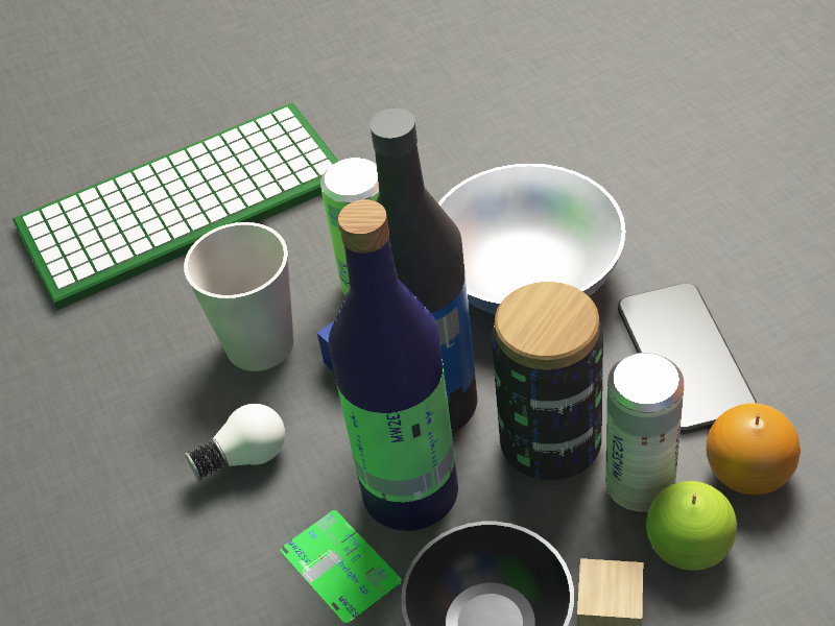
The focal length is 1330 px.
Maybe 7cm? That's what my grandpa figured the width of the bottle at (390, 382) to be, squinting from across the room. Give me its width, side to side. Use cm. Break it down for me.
Depth ~ 90.6 cm
Opposite edges: (334, 372), (441, 357)
Apparent size = sqrt((441 - 334)**2 + (372 - 357)**2) = 108 px
Real size = depth * apparent size / focal length = 90.6 * 108 / 1330 = 7.4 cm
